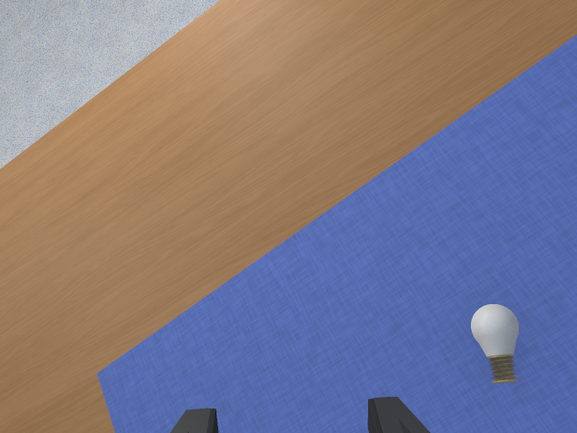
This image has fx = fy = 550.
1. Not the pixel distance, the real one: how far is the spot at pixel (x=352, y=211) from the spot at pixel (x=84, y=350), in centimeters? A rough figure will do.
29
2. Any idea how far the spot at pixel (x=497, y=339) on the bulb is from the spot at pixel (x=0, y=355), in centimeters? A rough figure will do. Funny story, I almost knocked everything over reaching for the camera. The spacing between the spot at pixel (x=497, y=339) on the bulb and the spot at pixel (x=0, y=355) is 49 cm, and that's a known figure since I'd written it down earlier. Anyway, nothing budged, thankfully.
49
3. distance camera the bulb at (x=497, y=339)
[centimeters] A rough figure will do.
36
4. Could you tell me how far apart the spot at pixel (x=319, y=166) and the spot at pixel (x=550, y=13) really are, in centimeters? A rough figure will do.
22
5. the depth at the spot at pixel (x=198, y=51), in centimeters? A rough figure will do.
58
